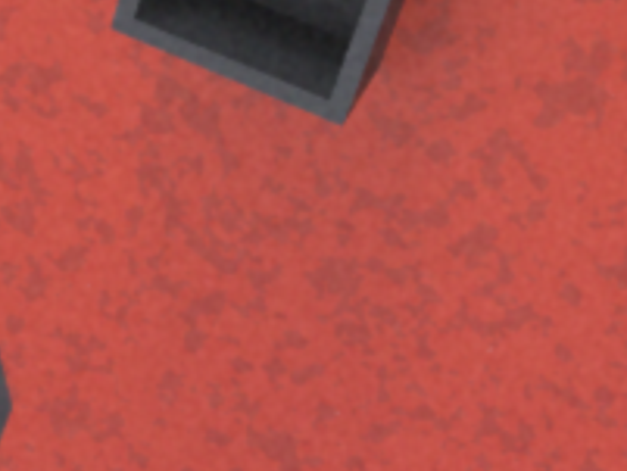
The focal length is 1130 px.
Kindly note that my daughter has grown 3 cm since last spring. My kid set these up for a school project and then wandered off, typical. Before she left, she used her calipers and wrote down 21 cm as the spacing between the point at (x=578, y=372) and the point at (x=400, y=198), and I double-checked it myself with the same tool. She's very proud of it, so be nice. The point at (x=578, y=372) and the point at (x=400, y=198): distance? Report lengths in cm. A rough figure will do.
21 cm

